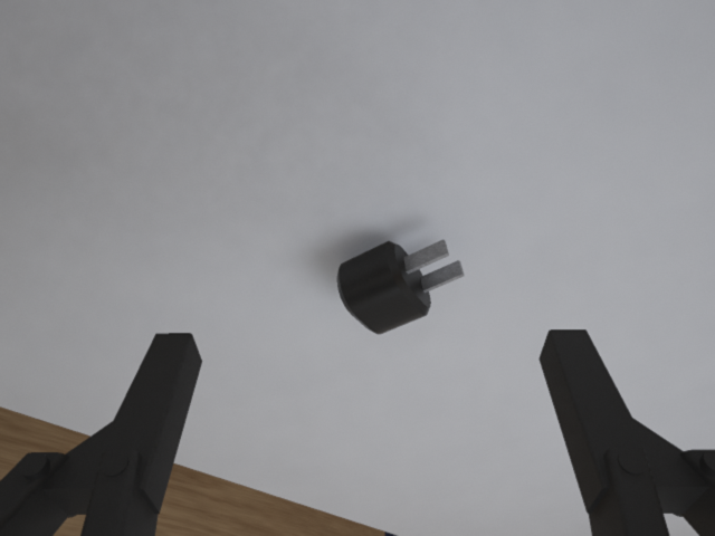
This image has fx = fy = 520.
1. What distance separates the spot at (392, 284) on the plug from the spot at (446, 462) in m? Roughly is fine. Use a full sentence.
The straight-line distance between the spot at (392, 284) on the plug and the spot at (446, 462) is 0.23 meters.
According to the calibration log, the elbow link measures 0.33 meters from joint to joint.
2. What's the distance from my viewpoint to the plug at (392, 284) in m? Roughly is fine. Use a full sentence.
Relative to the camera, the plug at (392, 284) sits at a depth of 0.16 meters.
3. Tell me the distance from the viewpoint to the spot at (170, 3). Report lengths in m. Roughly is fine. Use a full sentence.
The spot at (170, 3) is at a depth of 0.12 meters.
